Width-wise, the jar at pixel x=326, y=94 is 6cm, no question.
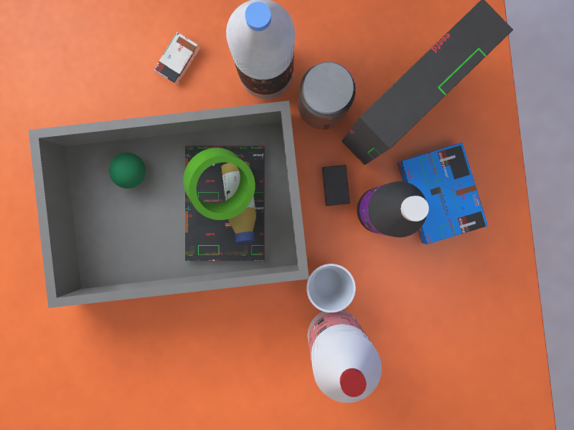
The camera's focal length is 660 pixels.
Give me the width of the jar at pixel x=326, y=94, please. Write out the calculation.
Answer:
True span ≈ 6.0 cm (as stated)
Answer: 6.0 cm
